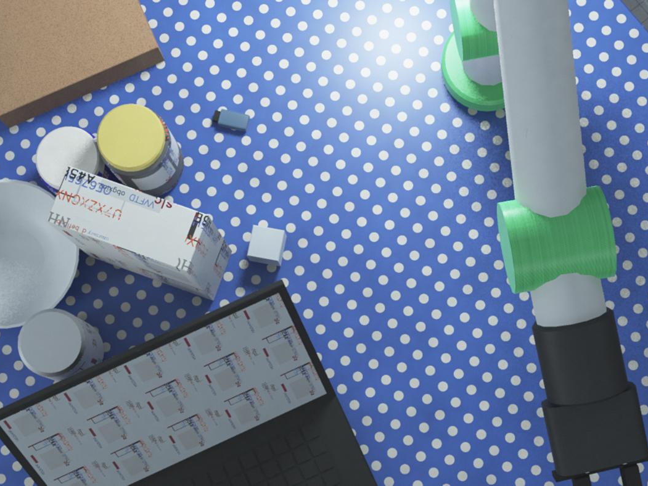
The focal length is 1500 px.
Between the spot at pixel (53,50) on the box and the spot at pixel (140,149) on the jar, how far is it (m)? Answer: approx 0.2 meters
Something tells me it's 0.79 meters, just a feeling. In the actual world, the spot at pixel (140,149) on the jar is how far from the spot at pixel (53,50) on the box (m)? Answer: Just about 0.2 meters.
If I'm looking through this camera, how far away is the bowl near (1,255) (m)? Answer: Its depth is about 1.74 meters.
